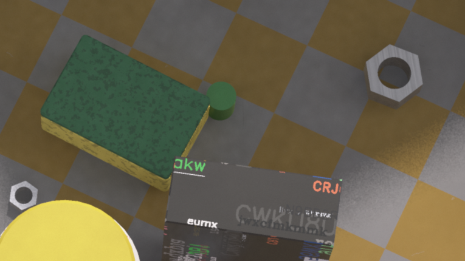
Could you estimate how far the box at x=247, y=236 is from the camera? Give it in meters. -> Roughly 1.43 m.
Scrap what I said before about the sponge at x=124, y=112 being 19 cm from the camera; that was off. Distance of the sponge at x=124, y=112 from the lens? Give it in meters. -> Roughly 1.59 m.
